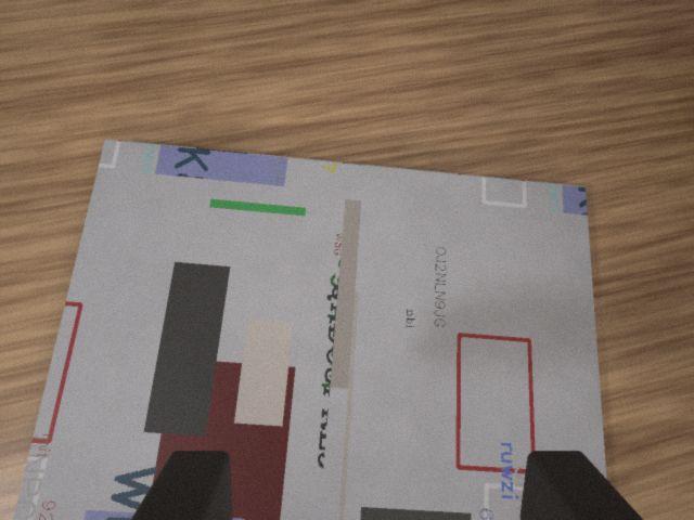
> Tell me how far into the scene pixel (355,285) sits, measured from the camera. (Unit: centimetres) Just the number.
17.1
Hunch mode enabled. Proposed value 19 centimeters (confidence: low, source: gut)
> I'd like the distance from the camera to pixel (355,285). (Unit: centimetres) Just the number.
17.1
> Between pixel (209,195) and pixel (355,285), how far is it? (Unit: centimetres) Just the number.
7.7
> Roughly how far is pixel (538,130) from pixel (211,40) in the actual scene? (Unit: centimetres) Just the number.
18
